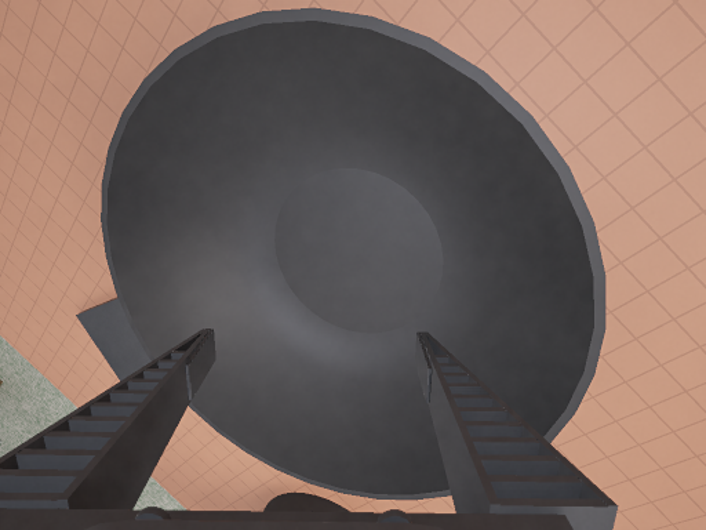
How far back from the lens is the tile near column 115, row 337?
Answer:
about 278 mm
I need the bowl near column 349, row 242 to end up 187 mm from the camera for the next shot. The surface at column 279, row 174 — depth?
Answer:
about 194 mm
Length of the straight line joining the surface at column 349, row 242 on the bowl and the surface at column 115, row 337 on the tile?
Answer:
about 175 mm
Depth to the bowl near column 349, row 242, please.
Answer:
about 197 mm
